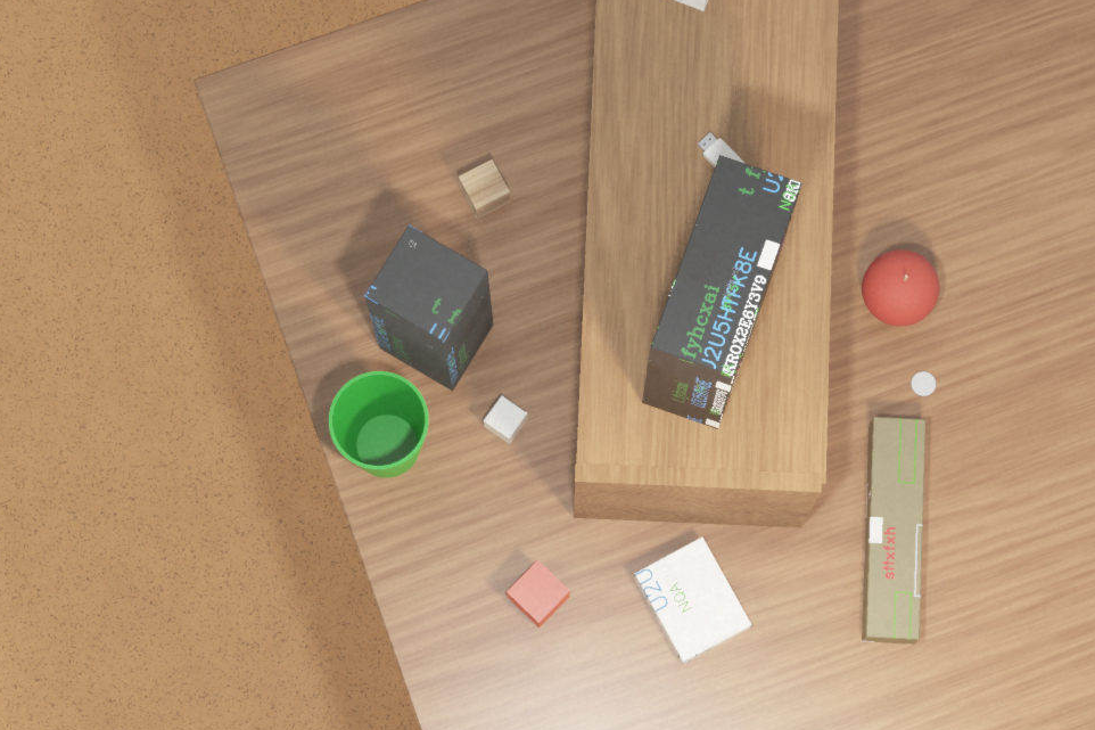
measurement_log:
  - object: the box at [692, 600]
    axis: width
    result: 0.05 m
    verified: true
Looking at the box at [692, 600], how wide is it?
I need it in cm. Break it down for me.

Actual span: about 5.0 cm (your figure)
There's nothing to calculate: the width is 5.0 cm.
